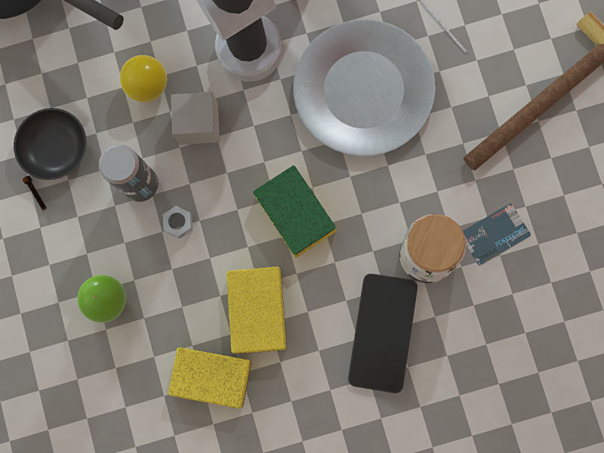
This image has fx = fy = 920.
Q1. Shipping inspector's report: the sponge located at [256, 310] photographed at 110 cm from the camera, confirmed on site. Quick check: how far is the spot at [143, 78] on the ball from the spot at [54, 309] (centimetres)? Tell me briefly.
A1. It comes to 30 cm.

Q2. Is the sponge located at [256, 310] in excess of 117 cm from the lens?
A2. no

